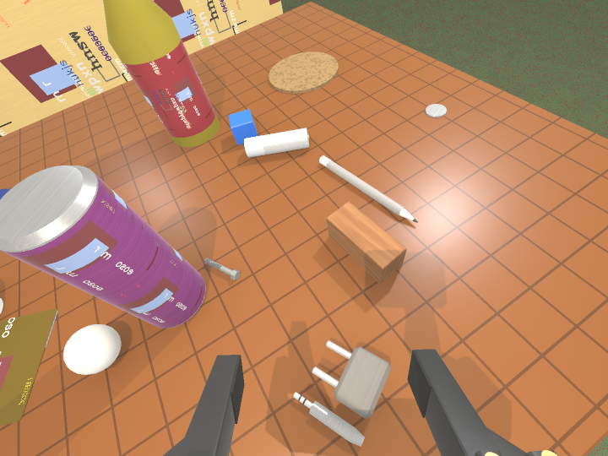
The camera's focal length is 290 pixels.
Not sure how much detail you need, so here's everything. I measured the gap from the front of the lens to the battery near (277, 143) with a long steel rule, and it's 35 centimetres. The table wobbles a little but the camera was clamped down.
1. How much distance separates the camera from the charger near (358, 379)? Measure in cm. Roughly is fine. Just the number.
20
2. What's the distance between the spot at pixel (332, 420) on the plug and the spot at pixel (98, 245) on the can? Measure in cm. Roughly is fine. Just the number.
18
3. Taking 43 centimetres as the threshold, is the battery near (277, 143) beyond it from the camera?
nope
